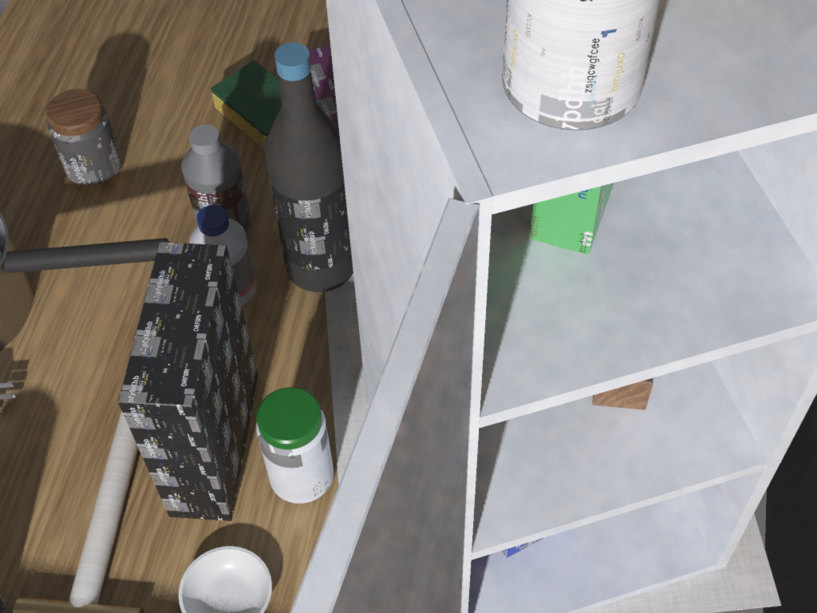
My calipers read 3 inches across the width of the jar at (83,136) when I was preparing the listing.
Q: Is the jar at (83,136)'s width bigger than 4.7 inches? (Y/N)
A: N
